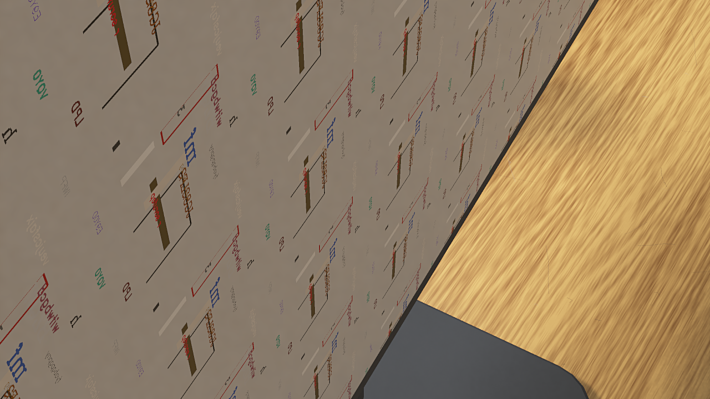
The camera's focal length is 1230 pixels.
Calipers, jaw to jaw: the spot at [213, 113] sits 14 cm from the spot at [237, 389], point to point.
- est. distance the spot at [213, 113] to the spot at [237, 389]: 14 cm
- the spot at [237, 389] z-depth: 42.2 cm
